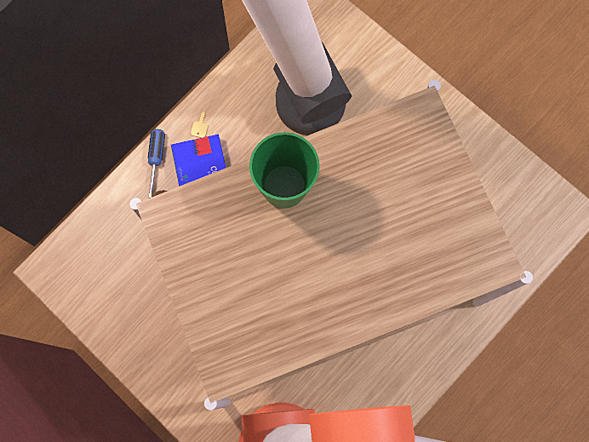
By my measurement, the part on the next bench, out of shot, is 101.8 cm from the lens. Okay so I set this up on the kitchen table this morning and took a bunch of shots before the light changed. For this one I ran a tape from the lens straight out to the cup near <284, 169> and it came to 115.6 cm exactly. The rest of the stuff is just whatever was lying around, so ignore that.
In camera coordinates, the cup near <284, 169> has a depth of 115.6 cm.
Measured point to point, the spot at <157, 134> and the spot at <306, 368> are 43.6 cm apart.
